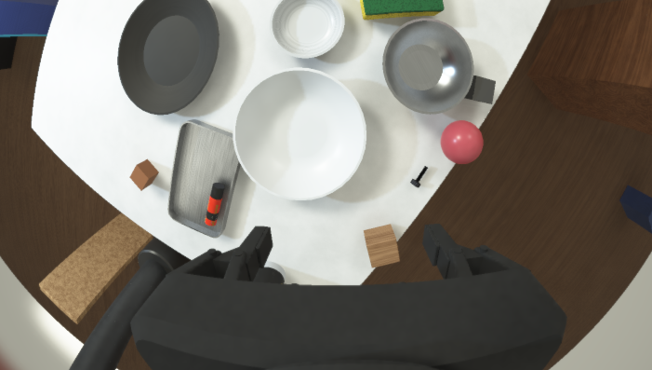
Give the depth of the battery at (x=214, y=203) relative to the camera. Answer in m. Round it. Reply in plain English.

About 0.36m.

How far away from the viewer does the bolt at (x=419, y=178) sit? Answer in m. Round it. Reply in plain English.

Roughly 0.35m.

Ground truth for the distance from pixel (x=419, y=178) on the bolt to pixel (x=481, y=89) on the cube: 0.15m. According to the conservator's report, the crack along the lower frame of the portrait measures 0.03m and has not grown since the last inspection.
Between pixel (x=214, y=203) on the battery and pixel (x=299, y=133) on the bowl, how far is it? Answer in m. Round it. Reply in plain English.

0.16m

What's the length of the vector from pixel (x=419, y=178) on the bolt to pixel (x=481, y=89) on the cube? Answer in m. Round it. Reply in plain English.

It comes to 0.15m.

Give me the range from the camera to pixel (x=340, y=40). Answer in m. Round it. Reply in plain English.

That's 0.31m.

